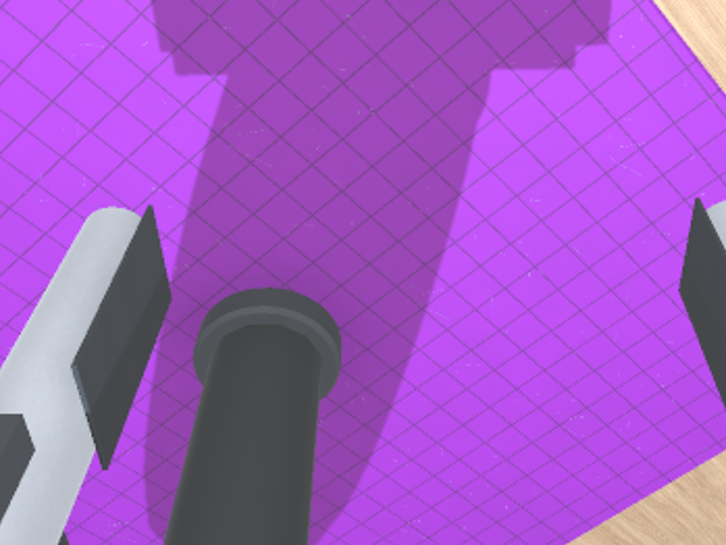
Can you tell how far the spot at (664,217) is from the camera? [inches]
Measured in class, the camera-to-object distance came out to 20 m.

About 20 inches, going by the photo. Is 20 m a typo?

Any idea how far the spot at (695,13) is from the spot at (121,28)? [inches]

Estimated: 36.6 inches.

